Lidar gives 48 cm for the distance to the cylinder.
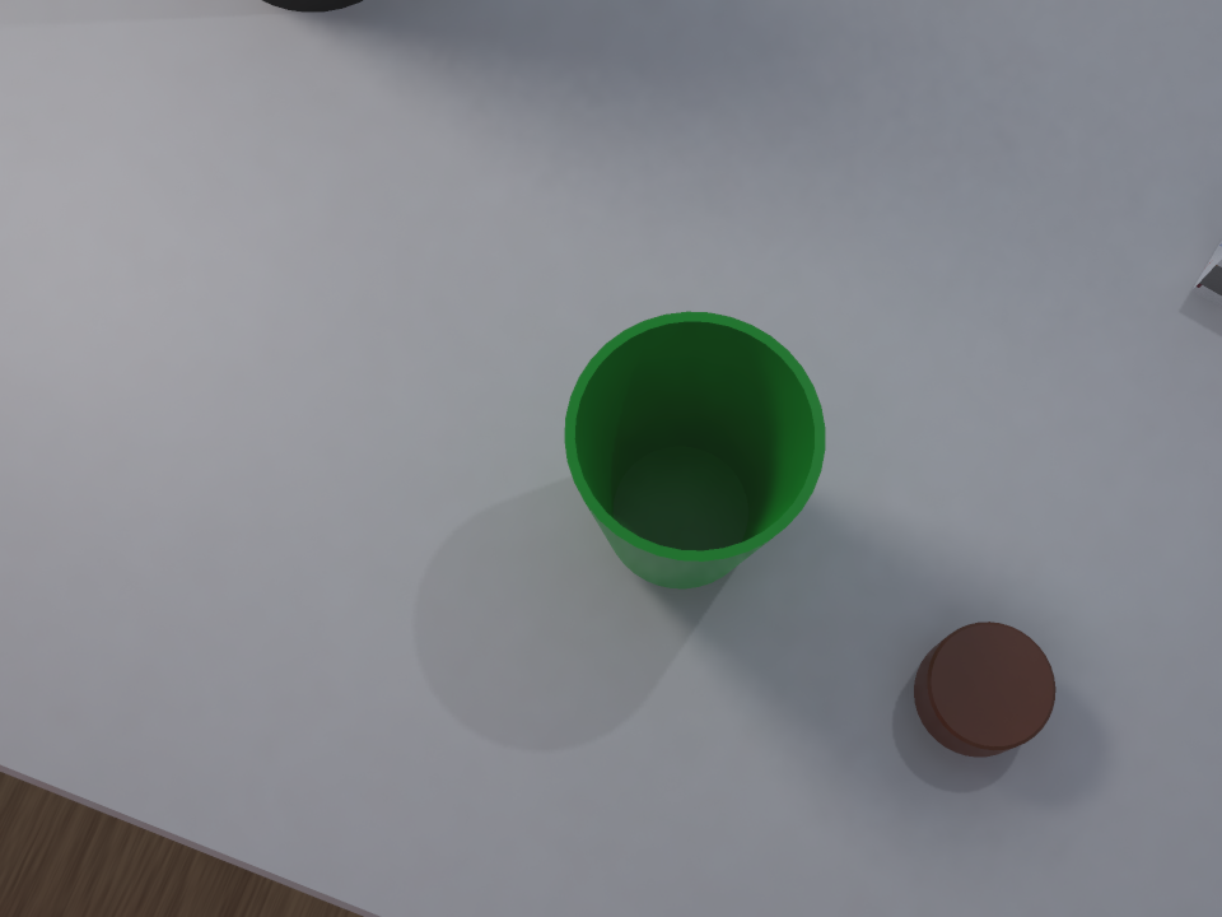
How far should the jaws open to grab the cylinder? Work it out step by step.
Depth = 48.0 cm (given)
Opposite edges: (927, 728), (1041, 652)
Span in the image = sqrt((1041 - 927)**2 + (728 - 652)**2) = 137 px
Focal length ~ 1550 px
Physical span = depth * span in the image / focal length = 48.0 * 137 / 1550 = 4.2 cm
